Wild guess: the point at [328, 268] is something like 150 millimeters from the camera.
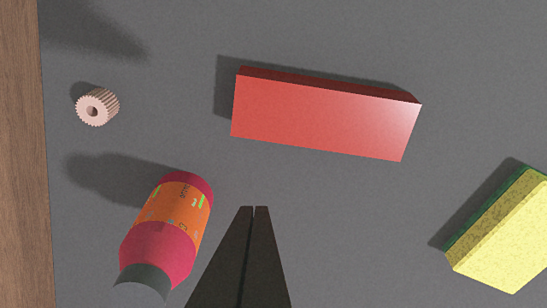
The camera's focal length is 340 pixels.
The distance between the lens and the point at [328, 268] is 303 millimeters.
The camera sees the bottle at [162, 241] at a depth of 199 millimeters.
